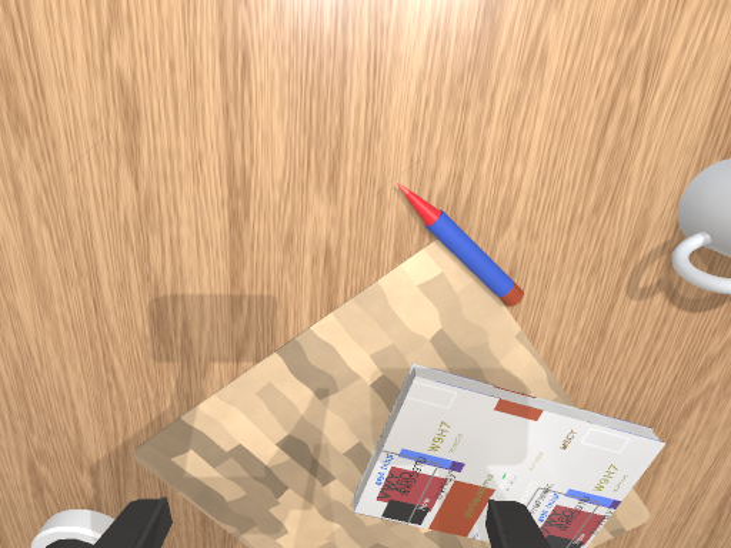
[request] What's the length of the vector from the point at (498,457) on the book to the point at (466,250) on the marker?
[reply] Roughly 0.208 metres
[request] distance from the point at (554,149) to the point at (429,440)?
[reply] Roughly 0.265 metres
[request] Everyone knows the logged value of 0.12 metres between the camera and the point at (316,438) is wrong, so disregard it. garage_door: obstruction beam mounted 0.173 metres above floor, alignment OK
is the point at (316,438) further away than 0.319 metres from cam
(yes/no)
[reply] Yes
